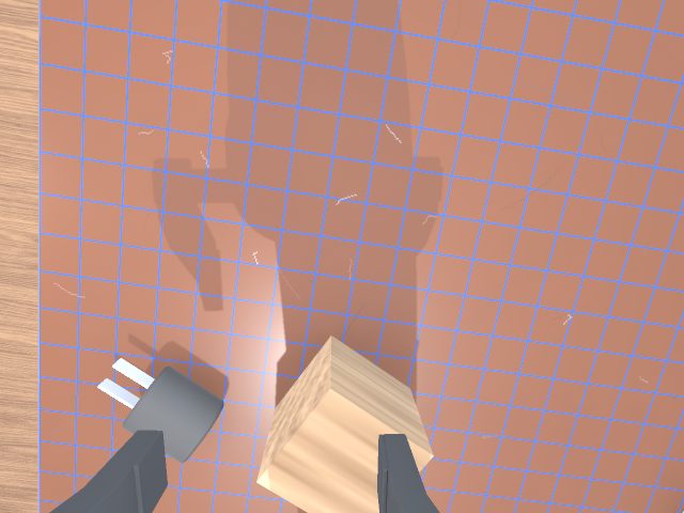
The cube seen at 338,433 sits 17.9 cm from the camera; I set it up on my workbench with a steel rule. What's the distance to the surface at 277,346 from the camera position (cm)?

23.2 cm

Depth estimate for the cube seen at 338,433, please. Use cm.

17.9 cm

